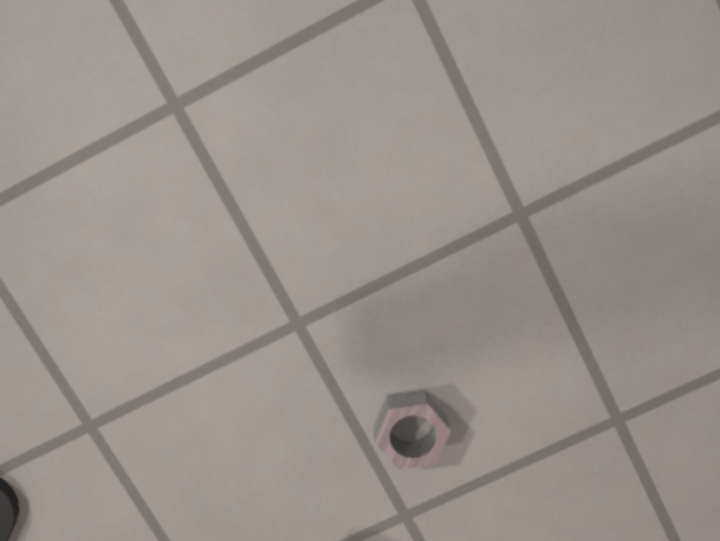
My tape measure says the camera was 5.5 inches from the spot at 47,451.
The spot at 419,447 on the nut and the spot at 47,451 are 2.5 inches apart.
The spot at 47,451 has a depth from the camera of 5.5 inches.
